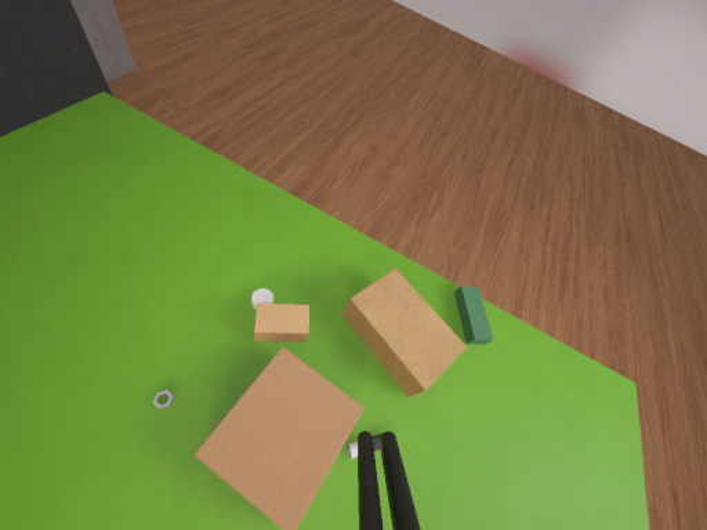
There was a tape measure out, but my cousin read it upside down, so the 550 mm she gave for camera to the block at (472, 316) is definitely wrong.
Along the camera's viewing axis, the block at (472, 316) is 436 mm out.
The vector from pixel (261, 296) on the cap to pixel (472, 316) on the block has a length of 295 mm.
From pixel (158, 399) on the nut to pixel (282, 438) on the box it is 141 mm.
